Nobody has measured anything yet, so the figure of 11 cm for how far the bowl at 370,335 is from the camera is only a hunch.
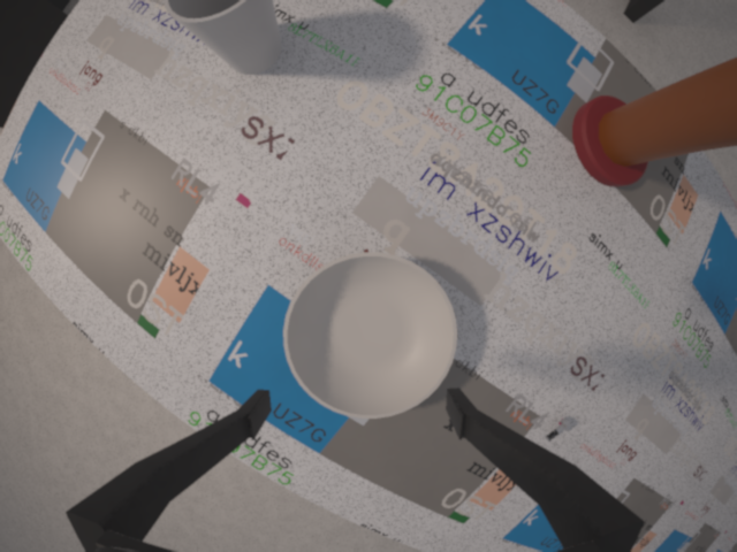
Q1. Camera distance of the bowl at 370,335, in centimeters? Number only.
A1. 29.8

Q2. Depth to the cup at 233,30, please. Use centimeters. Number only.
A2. 19

